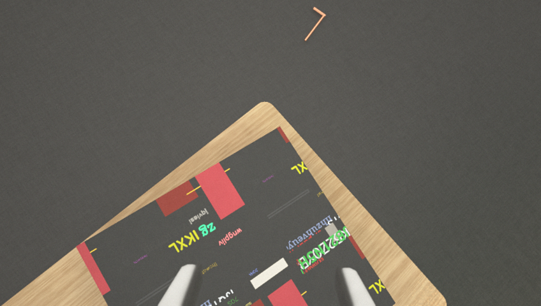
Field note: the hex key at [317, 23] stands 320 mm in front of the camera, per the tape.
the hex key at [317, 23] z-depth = 320 mm
